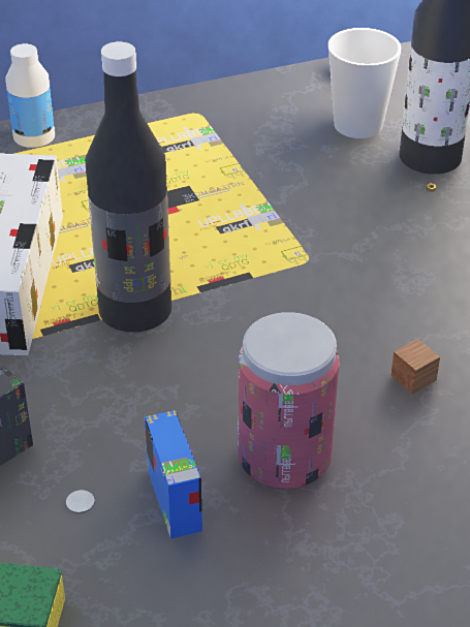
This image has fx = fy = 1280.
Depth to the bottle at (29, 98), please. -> Approx. 1.513 metres
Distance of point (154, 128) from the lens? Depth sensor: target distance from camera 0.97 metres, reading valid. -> 0.97 metres
